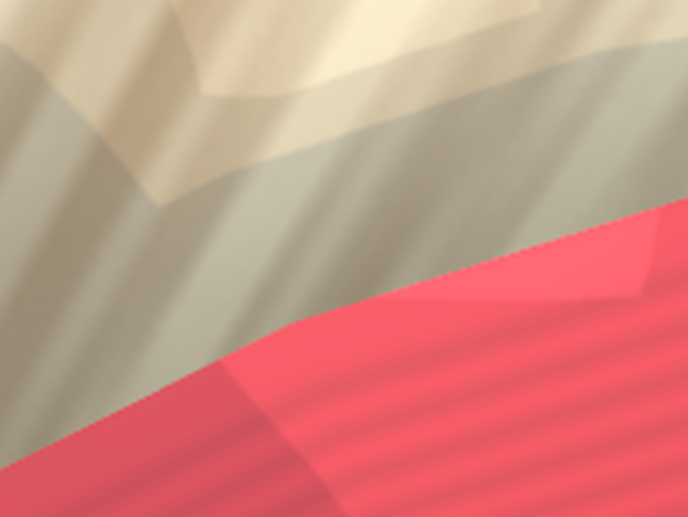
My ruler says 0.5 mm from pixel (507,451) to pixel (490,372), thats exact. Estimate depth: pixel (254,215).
I'd estimate 9.9 cm.
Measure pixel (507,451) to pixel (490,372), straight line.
I think there's been a mix-up: it looks like 0.5 cm, not 0.5 mm.
